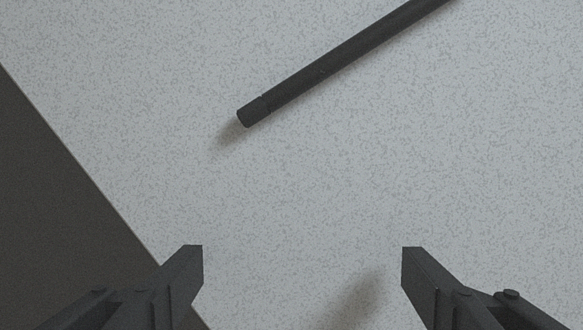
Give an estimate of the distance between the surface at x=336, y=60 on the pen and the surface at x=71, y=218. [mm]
1065 mm

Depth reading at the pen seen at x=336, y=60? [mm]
150 mm

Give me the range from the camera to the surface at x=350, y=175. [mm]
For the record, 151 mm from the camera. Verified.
151 mm

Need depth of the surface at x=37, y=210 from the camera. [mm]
873 mm

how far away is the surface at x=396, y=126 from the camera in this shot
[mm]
148 mm

